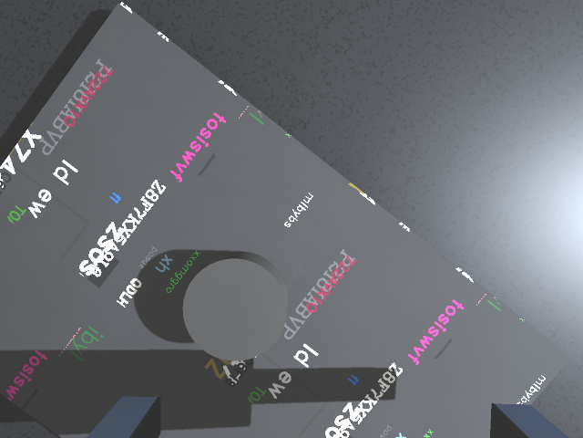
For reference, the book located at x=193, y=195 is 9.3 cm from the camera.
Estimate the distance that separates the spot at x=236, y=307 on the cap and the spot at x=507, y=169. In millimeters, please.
77 mm.
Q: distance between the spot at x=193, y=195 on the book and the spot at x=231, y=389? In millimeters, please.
49 mm.
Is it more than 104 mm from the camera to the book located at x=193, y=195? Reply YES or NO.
NO.
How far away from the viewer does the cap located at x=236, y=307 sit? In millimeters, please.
84 mm.
